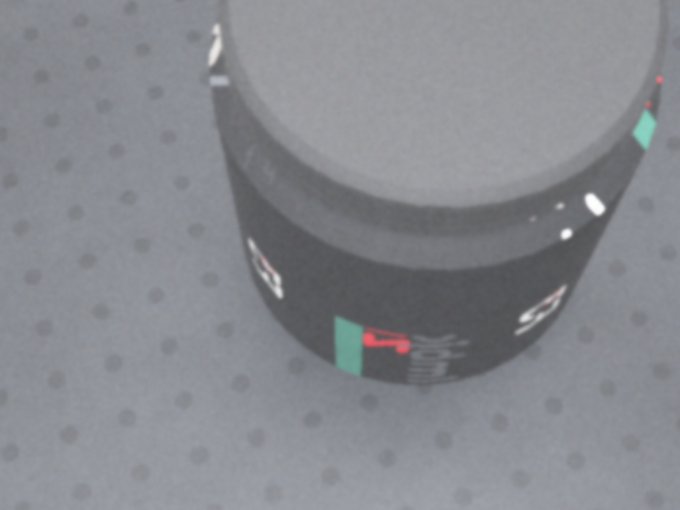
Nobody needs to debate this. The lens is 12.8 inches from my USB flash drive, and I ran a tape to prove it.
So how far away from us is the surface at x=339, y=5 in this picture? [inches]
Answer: 7.5 inches
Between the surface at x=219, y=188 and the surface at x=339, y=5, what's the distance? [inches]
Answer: 4 inches
